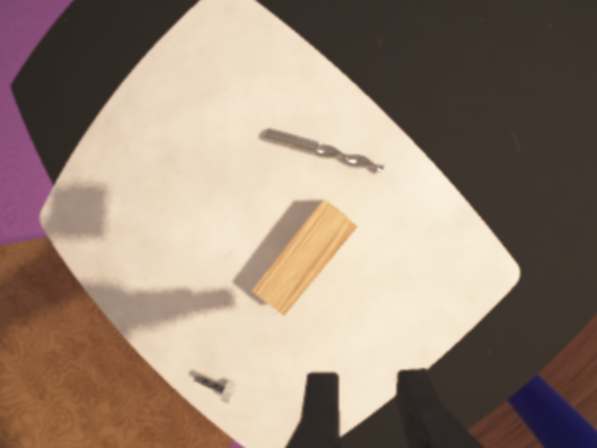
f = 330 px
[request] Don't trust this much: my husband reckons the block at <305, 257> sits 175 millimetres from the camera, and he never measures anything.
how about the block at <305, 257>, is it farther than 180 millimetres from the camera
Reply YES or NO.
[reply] YES
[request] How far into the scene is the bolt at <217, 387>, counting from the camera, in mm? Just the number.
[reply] 258
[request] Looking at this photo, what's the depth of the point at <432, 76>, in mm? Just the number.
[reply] 229
